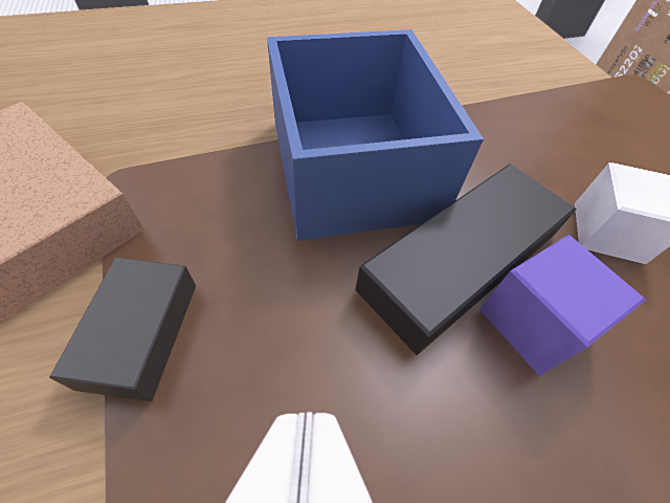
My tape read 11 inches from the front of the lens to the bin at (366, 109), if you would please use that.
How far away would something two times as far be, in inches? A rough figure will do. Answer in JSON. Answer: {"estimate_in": 22}
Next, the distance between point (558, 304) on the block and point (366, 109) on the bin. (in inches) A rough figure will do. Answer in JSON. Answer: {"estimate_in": 7}
